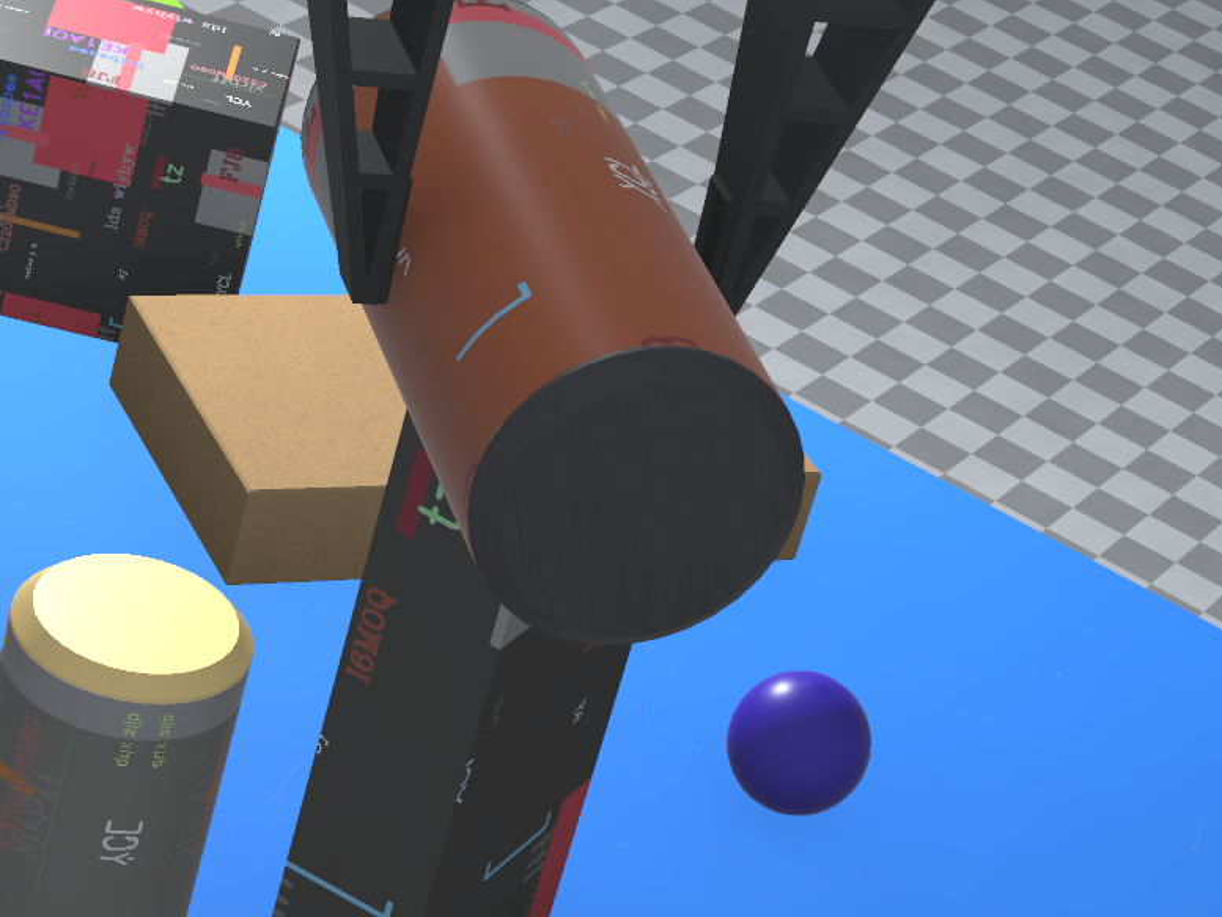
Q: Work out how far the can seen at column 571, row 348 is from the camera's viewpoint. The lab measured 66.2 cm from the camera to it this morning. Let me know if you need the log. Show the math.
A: Distance: about 66.2 cm, as given
Answer: 66.2 cm
